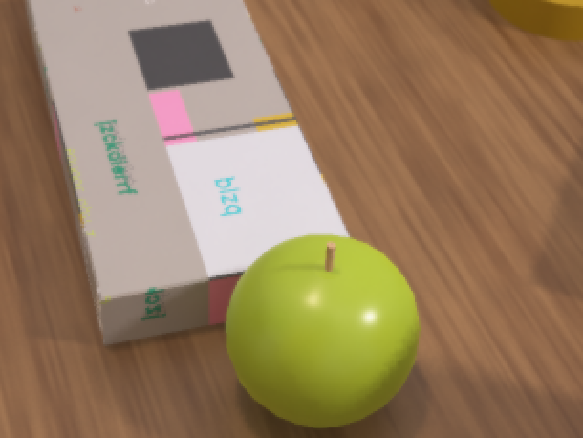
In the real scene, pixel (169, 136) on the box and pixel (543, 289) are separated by 147 millimeters, point to point.
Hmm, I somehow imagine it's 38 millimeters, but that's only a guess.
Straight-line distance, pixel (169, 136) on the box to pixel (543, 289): 147 millimeters.
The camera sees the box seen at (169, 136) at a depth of 436 millimeters.
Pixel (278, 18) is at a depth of 534 millimeters.
